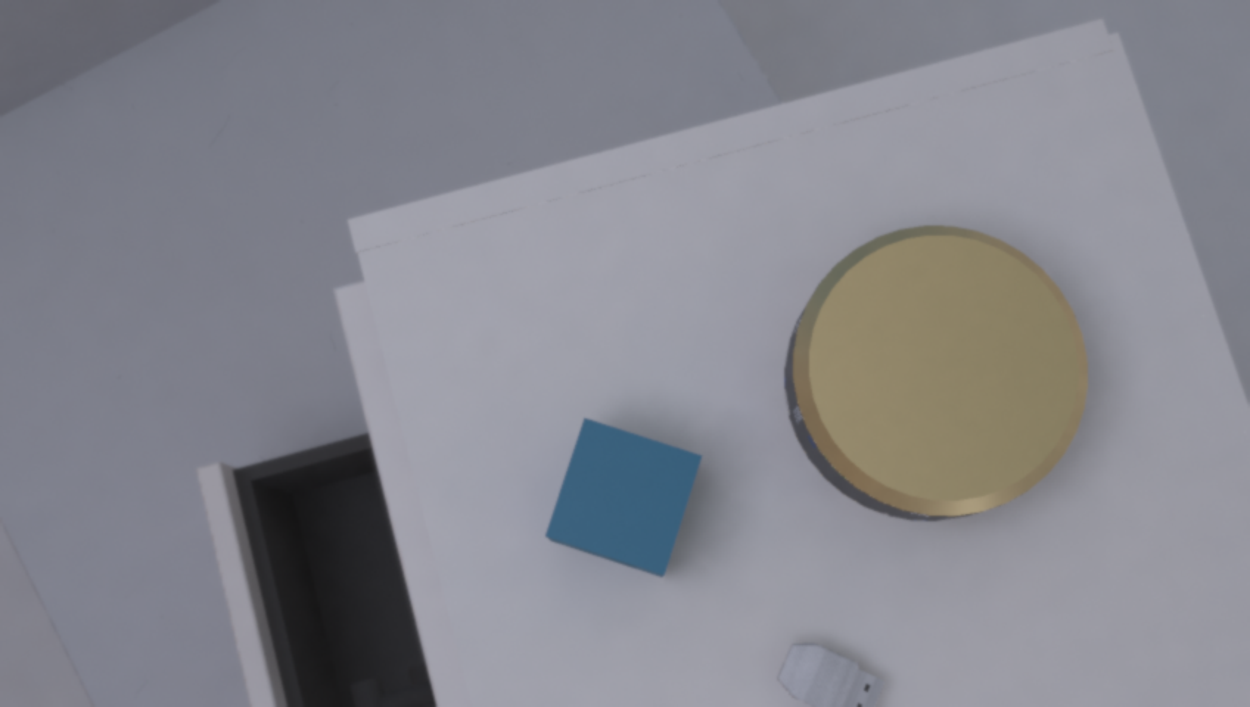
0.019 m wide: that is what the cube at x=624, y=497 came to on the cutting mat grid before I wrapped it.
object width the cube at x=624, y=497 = 0.019 m
